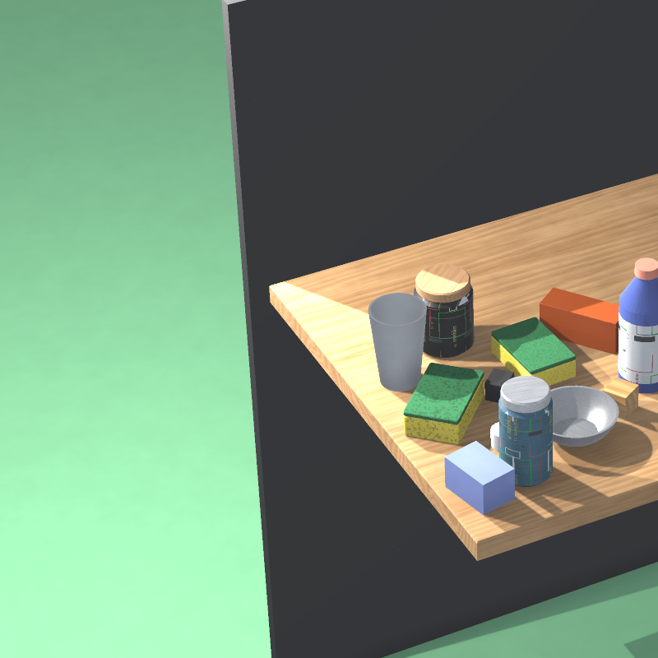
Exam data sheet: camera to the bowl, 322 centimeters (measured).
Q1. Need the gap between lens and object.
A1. 322 centimeters

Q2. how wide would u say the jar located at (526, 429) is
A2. ~6 centimeters

